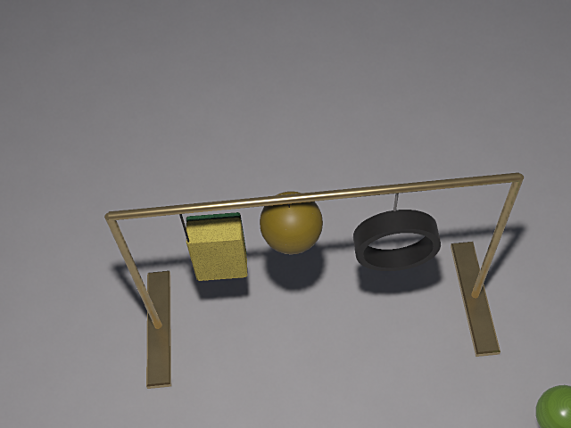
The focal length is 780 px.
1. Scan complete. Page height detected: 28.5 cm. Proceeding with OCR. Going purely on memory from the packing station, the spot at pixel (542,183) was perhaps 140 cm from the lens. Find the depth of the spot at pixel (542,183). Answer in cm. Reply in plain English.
110.8 cm or so.
